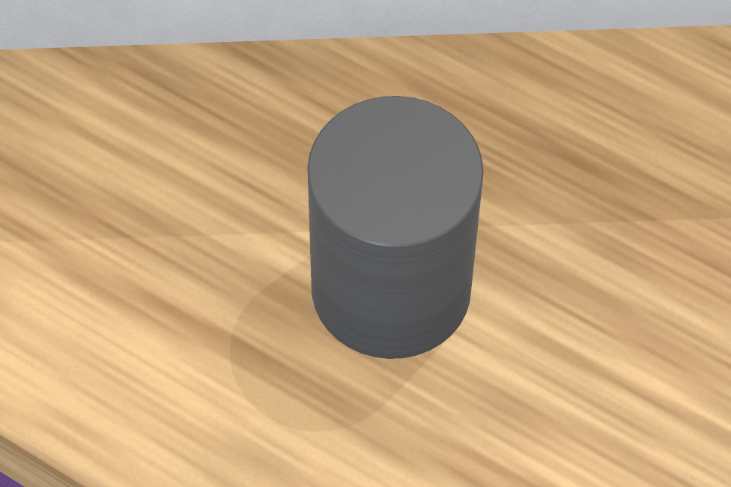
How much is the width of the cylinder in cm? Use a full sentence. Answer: The span of the cylinder from edge to edge is 3.4 centimeters.
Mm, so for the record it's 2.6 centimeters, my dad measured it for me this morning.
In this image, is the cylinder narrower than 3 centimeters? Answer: Yep
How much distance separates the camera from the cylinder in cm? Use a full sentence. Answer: The camera is separated from the cylinder by 32.4 centimeters.
